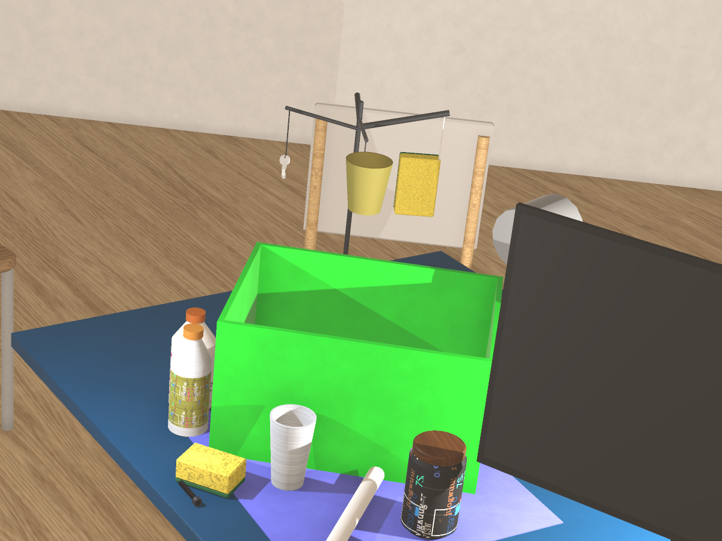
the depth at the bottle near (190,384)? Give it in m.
Around 2.15 m
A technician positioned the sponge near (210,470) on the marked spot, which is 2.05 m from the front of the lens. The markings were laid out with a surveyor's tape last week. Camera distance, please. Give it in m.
2.05 m
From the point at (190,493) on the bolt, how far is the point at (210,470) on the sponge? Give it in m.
Around 0.04 m
